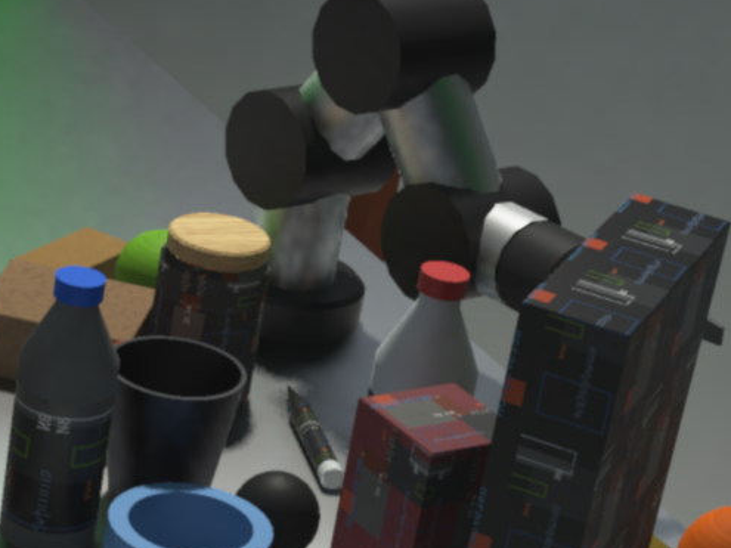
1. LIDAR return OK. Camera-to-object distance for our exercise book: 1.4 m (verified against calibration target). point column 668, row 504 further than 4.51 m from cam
No.
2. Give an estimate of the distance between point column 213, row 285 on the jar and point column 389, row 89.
About 0.18 m.
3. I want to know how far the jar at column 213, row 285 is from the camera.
About 1.7 m.
